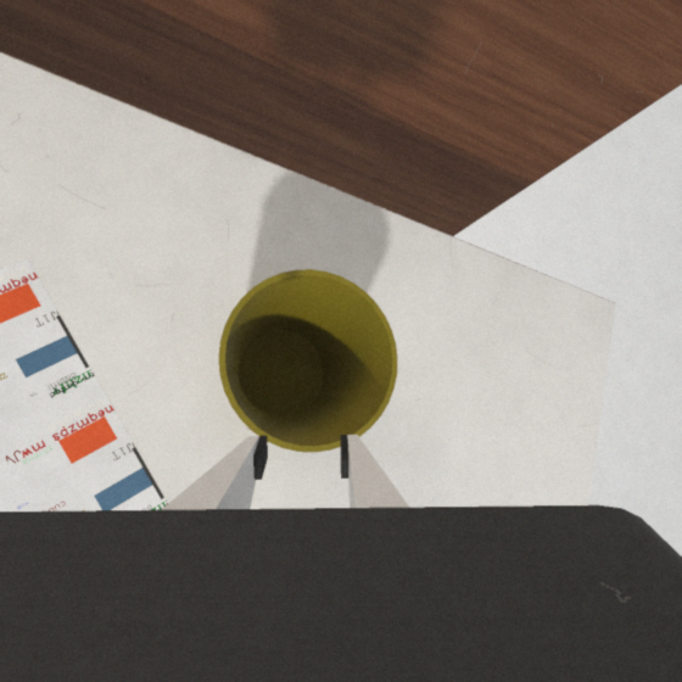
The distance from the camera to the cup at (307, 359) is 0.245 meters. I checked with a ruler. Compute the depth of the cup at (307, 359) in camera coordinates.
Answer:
0.245 meters
